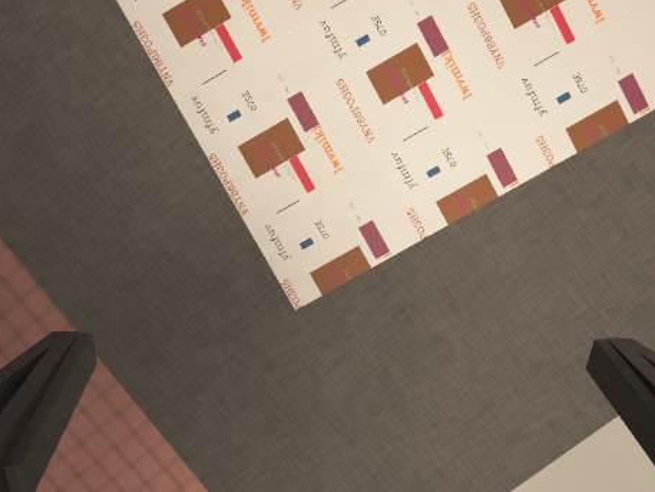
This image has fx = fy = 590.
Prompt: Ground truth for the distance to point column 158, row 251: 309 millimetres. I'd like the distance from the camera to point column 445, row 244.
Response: Depth: 316 millimetres.

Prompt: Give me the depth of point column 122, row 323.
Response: The camera is 311 millimetres from point column 122, row 323.

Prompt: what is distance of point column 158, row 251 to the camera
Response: The stated value is 309 millimetres.

